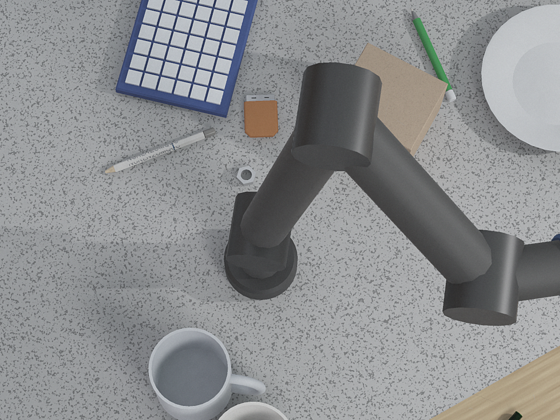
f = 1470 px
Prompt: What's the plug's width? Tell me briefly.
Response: Roughly 4 cm.

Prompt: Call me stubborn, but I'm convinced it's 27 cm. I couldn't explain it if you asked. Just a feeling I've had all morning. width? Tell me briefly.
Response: Roughly 4 cm.

